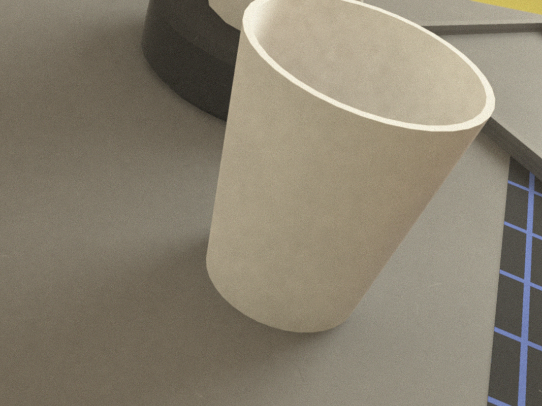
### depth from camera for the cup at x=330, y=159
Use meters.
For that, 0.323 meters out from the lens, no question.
That's given as 0.323 meters.

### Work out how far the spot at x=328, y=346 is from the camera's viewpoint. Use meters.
That's 0.387 meters.

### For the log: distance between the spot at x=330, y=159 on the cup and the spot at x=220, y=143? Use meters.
0.176 meters

